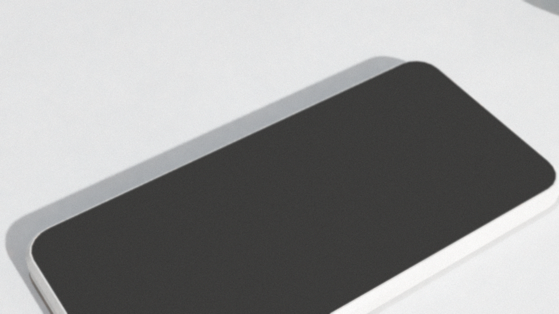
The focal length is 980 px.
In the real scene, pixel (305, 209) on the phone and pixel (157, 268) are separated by 4.7 centimetres, point to point.
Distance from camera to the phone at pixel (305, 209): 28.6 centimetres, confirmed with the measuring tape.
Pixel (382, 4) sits 36.8 centimetres from the camera.
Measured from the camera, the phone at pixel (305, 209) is 28.6 centimetres away.
